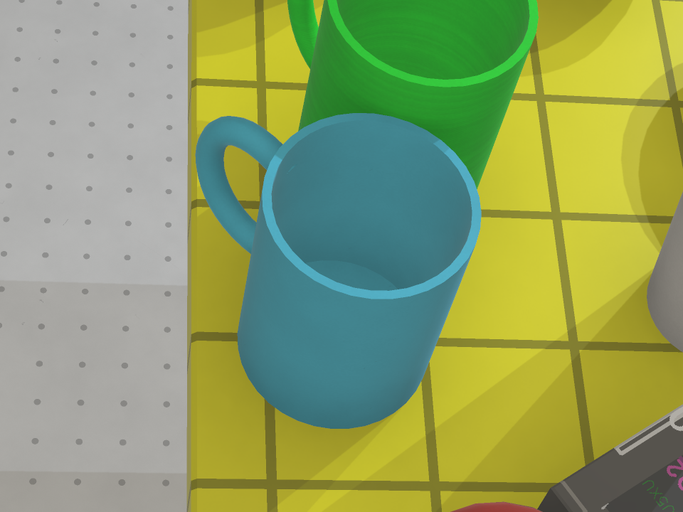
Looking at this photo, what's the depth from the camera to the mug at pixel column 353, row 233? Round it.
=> 59 cm
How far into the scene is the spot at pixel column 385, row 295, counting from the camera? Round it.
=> 50 cm
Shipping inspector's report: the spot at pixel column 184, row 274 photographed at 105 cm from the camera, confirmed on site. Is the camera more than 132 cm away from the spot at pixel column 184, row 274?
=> No
